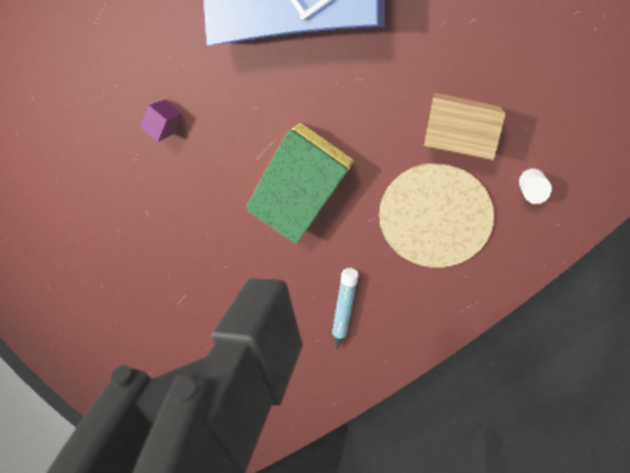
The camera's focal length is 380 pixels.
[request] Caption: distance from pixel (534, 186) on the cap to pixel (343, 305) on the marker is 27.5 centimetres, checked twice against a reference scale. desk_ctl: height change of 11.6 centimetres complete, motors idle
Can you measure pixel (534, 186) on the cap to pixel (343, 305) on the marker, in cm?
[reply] 27.5 centimetres.
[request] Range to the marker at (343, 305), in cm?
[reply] 48.6 centimetres.
